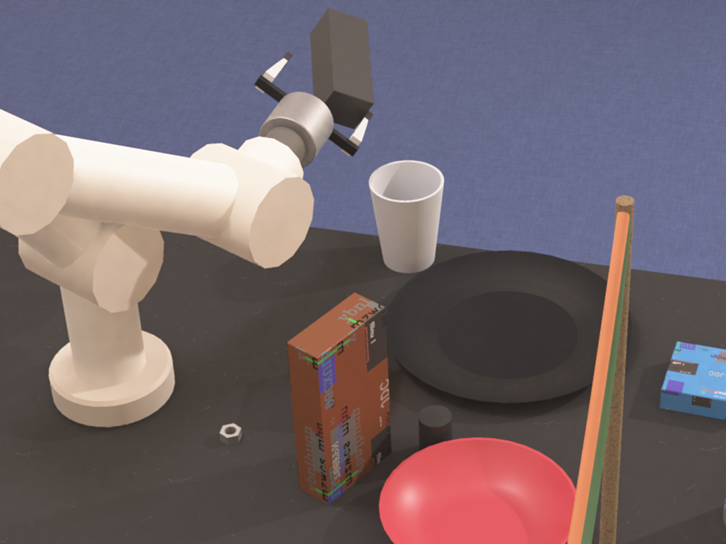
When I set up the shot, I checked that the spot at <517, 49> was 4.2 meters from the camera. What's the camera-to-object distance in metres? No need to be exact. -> 4.2 meters.
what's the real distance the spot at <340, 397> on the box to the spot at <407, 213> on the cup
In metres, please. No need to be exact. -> 0.3 meters.
